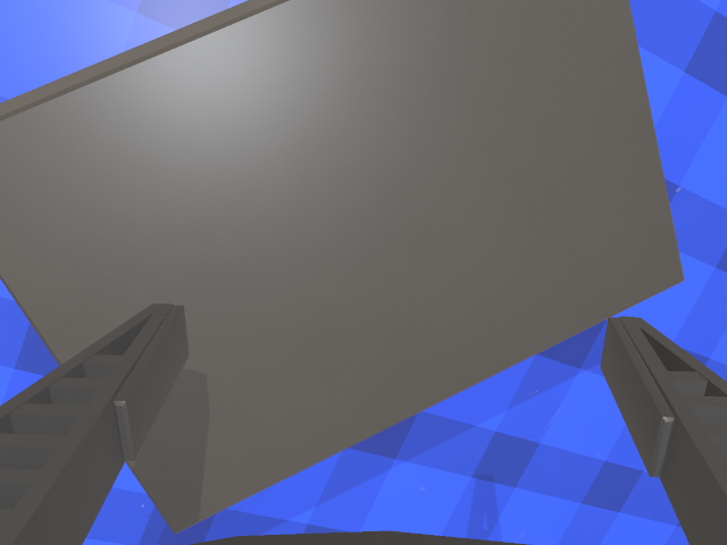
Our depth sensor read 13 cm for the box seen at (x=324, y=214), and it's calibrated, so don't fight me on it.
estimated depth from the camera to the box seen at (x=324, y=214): 13 cm
